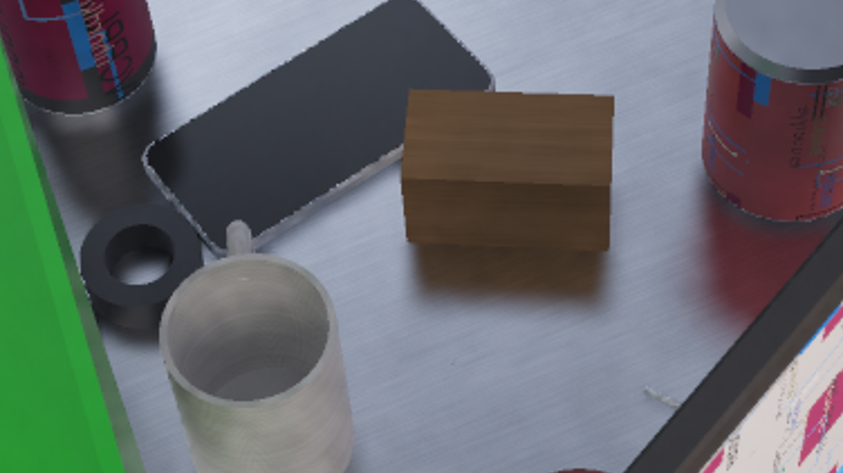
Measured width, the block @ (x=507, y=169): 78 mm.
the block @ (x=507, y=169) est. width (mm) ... 78
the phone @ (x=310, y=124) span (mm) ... 140
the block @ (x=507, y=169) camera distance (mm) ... 819
